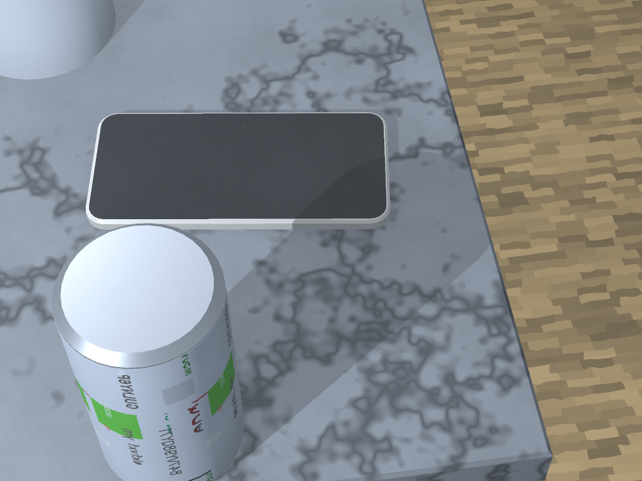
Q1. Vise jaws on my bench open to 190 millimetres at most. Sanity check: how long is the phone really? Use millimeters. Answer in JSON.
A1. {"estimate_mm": 158}

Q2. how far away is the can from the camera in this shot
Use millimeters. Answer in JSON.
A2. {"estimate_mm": 427}

